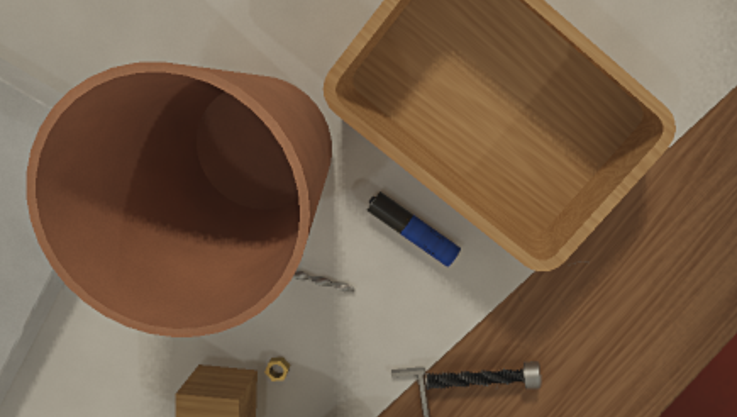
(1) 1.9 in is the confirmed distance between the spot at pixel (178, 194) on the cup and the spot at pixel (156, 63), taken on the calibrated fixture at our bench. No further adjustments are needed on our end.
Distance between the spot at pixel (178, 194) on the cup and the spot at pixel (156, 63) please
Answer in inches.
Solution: 1.9 in
